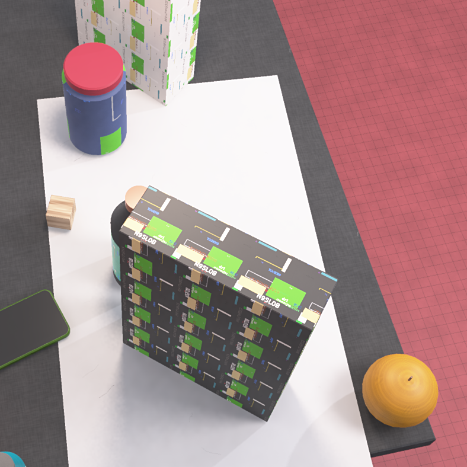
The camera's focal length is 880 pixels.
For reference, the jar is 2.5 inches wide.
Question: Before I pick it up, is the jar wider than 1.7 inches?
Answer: yes

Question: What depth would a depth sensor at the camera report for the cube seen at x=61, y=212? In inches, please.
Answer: about 36.6 inches

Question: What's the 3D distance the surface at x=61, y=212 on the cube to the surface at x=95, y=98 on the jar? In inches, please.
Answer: about 5 inches

